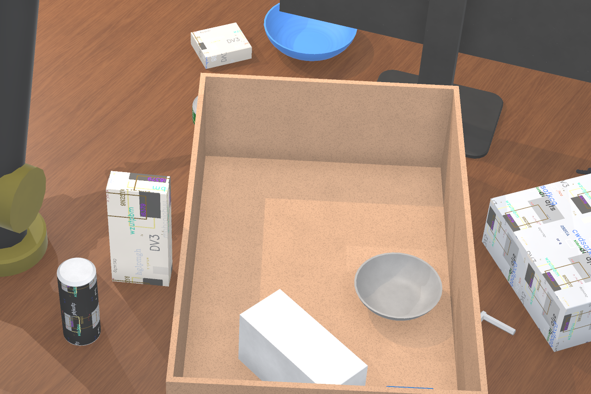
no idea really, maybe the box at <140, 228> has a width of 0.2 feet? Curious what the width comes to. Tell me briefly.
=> Maybe 0.3 feet.
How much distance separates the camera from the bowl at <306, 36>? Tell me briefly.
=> The depth is 8.1 feet.
